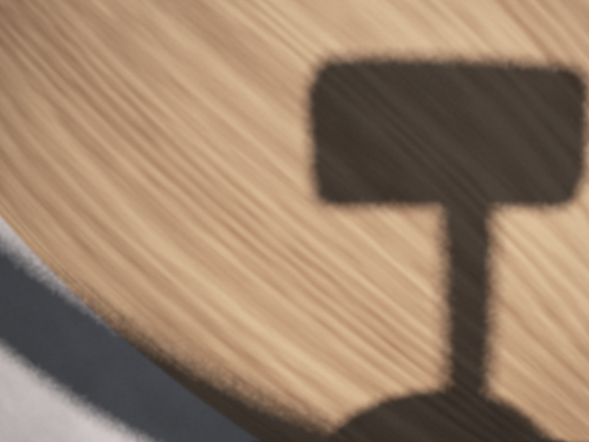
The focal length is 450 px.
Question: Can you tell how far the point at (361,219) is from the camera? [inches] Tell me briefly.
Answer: Looks like 4.5 in.

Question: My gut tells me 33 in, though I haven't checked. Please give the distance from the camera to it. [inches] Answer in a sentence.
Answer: It's roughly 4.5 in from the lens.

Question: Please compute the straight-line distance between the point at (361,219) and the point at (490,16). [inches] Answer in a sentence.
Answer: The distance is about 2.4 in.

